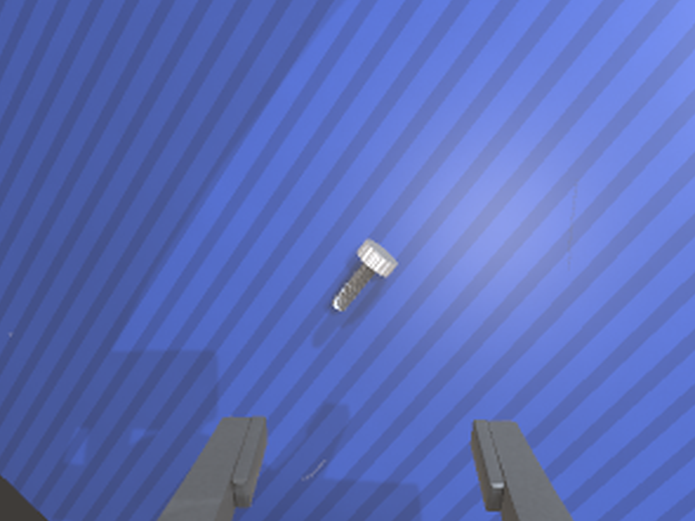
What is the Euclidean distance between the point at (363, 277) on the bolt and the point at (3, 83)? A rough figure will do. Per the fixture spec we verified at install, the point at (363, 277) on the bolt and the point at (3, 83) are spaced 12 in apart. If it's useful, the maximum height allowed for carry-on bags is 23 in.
12 in
